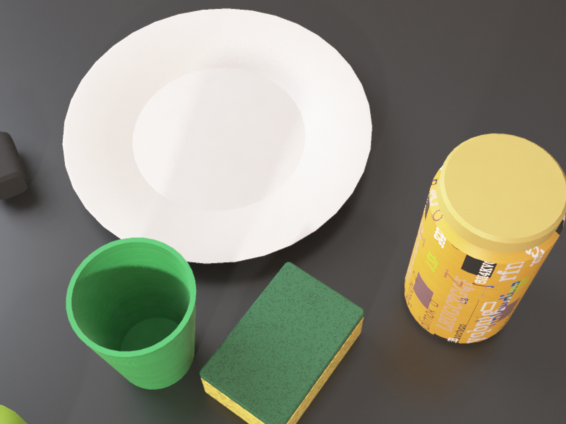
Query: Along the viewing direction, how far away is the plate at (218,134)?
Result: Roughly 626 millimetres
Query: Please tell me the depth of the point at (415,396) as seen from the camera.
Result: Roughly 529 millimetres
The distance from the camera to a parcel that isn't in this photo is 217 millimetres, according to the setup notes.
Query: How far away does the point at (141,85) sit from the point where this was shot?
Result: Roughly 645 millimetres
